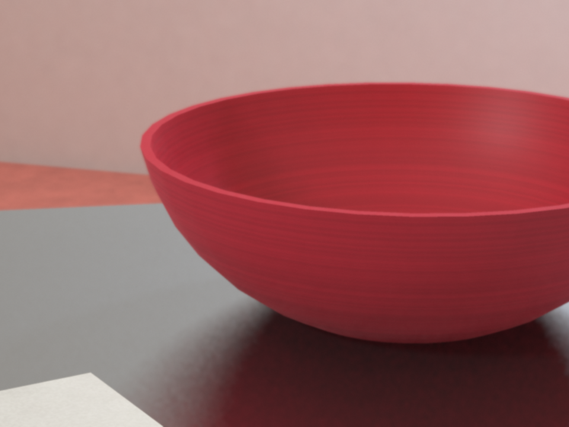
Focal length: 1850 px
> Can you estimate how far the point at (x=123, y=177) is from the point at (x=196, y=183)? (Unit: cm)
315.8
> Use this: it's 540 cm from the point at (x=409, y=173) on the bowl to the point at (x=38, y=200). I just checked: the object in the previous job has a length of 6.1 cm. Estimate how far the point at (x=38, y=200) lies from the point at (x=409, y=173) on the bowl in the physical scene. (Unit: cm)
540
